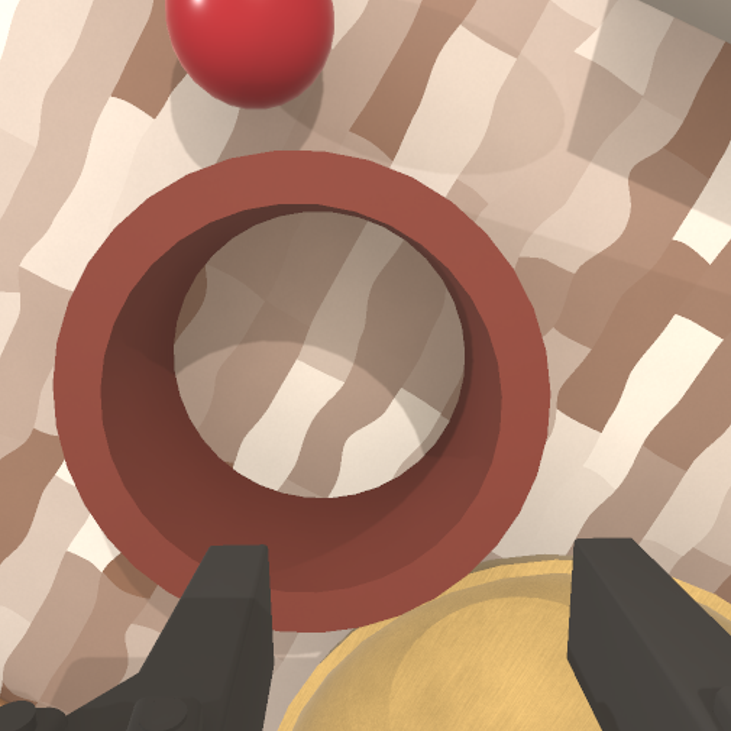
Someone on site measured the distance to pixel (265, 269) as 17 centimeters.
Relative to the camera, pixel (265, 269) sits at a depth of 17 centimeters.
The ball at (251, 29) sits 13 centimeters from the camera.
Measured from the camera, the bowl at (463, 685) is 19 centimeters away.
